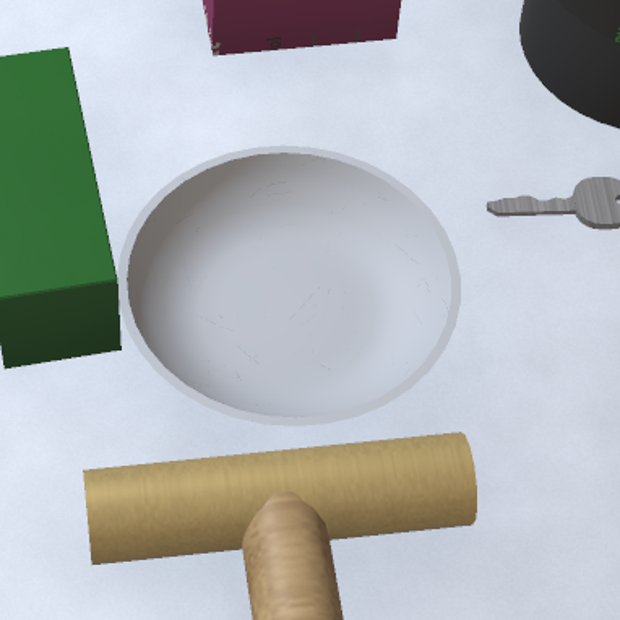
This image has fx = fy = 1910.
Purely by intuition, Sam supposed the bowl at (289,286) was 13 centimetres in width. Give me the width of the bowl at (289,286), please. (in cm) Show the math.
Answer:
Depth ≈ 58.2 cm
Edge pixels: (119, 286), (460, 286)
Span in pixels = 460 − 119 = 341 px
Real span = depth × span in pixels ÷ focal length = 58.2 × 341 ÷ 1910 = 10.4 cm
